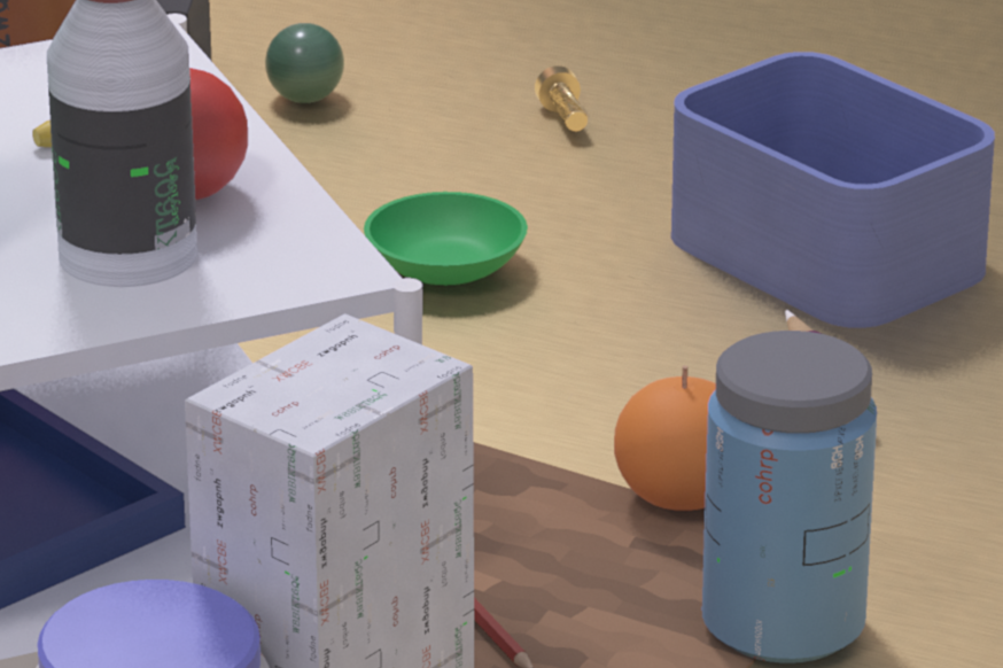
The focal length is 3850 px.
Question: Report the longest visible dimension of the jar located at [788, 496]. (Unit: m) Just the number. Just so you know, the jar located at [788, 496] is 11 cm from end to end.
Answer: 0.11

